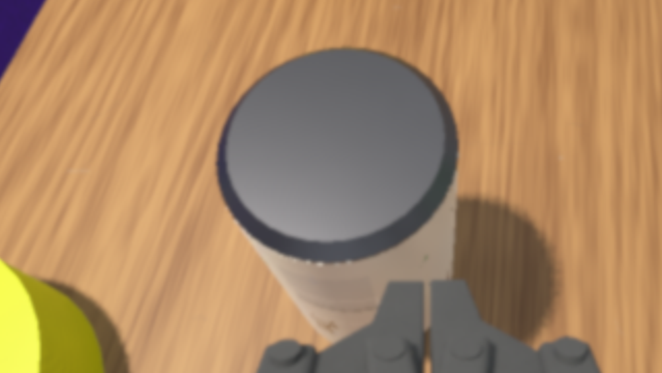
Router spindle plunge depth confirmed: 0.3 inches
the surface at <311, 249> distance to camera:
6.3 inches
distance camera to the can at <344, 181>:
6.4 inches
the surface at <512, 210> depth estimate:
11 inches
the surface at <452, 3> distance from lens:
13.2 inches
